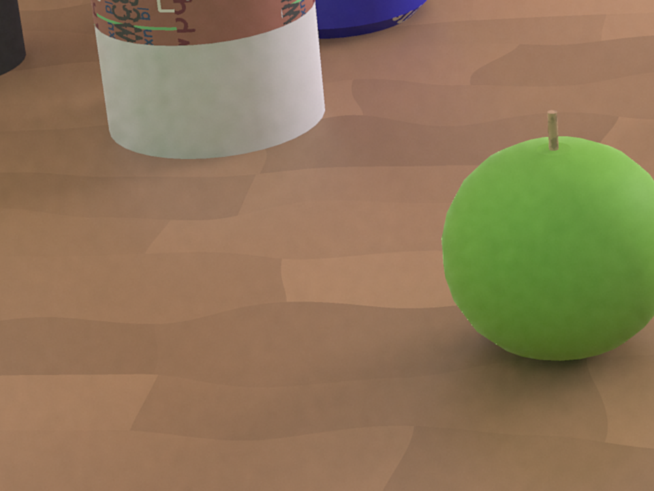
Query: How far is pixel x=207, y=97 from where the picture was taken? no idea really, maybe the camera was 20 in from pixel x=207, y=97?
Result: 27.1 in.
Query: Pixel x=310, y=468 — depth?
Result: 20 in.
